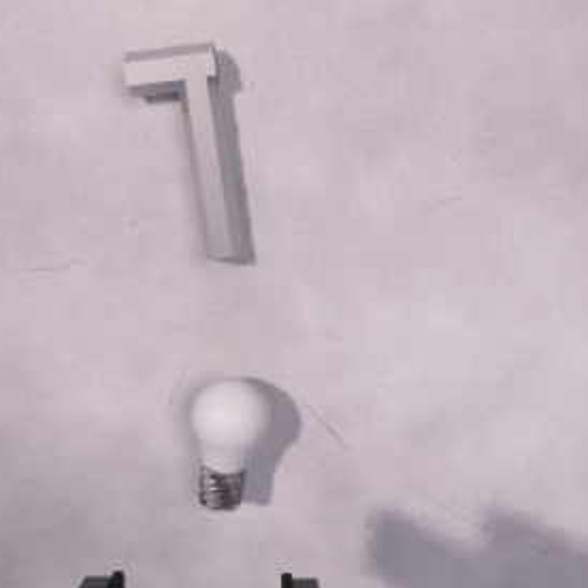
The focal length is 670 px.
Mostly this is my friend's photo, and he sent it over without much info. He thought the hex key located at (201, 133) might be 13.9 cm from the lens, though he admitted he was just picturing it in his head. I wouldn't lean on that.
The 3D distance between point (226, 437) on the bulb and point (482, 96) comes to 9.8 cm.
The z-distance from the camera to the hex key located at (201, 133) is 15 cm.
